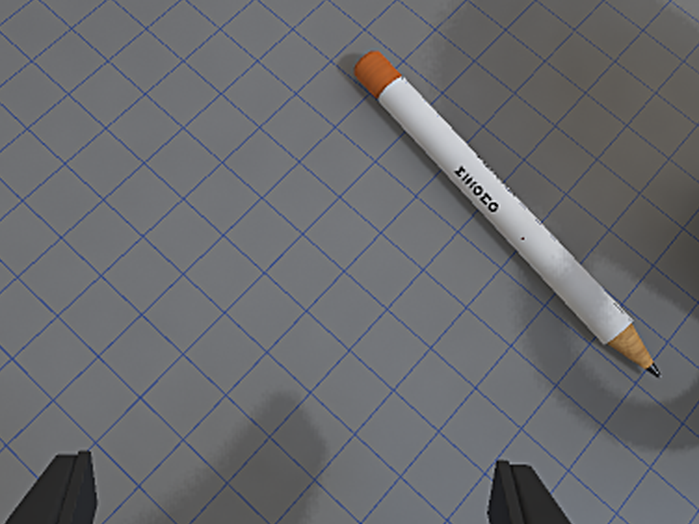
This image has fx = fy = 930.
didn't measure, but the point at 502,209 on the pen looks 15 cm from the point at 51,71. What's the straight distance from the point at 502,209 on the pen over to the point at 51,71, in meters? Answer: 0.118 m
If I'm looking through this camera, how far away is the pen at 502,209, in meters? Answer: 0.226 m
